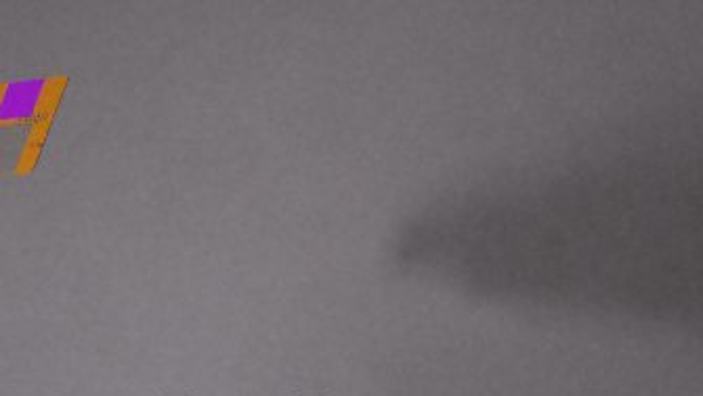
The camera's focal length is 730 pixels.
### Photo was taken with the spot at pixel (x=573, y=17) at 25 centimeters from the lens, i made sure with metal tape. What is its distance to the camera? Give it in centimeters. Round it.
That's 25 centimeters.

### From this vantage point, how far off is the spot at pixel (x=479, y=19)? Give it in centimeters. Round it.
It's 26 centimeters away.

